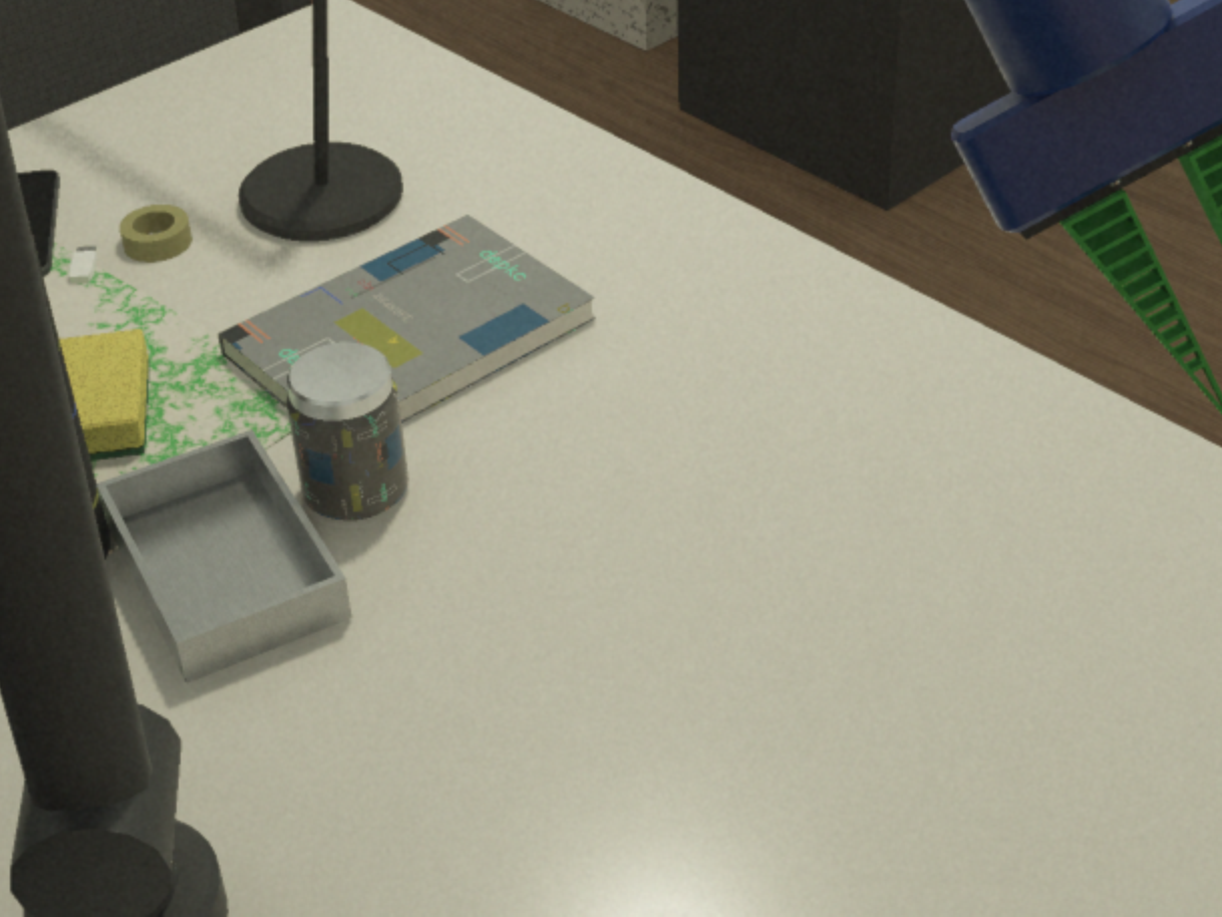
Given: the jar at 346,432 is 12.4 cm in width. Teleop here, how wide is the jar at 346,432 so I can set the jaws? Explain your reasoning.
Actual span ≈ 12.4 cm (given)
So the width is 12.4 cm.
